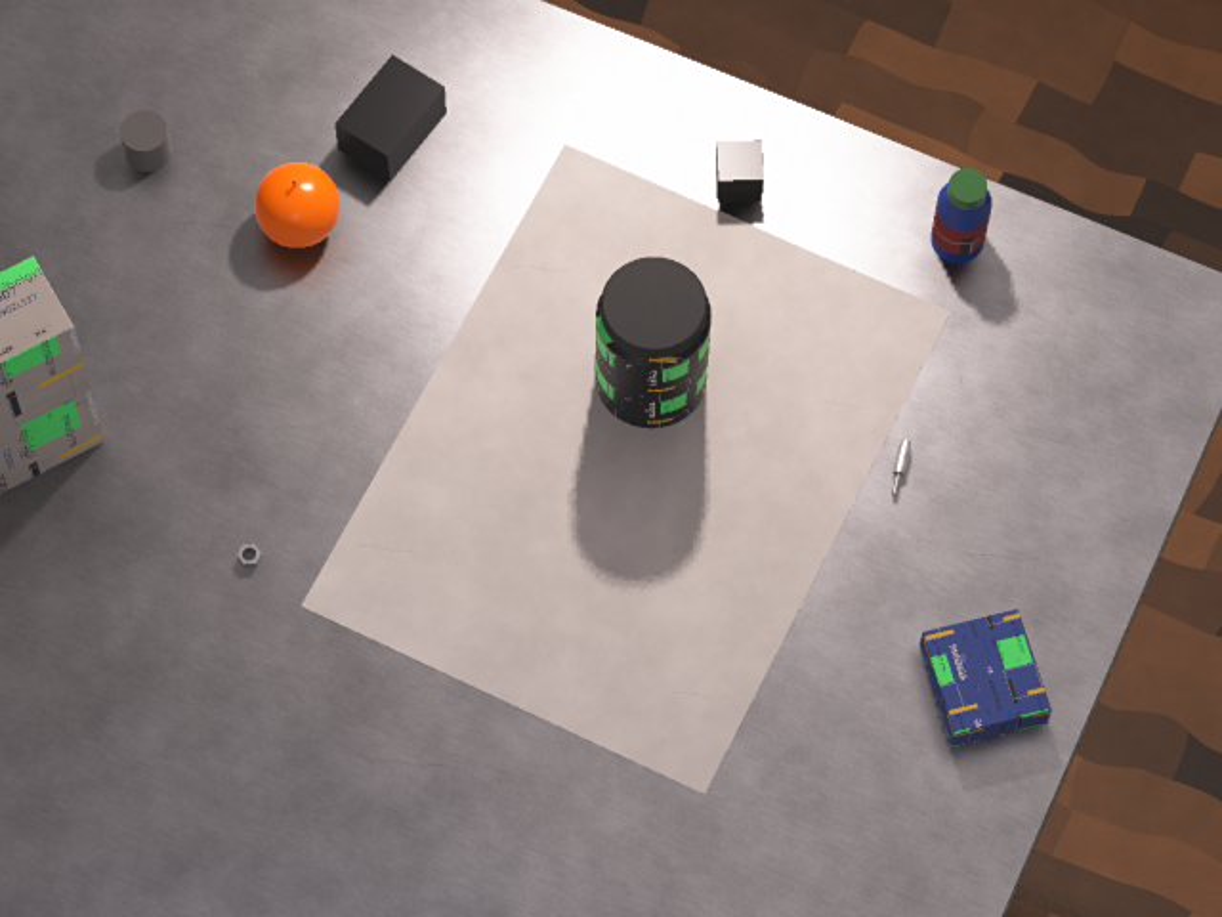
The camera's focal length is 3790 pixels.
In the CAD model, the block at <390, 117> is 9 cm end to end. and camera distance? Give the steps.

Actual size = 9.0 cm (your figure)
Edge pixels: (356, 159), (424, 76)
Size in the image = √((424 − 356)² + (159 − 76)²) = 107 px
Depth = focal length × actual size ÷ size in the image = 3790 × 9.0 ÷ 107 = 318.8 cm
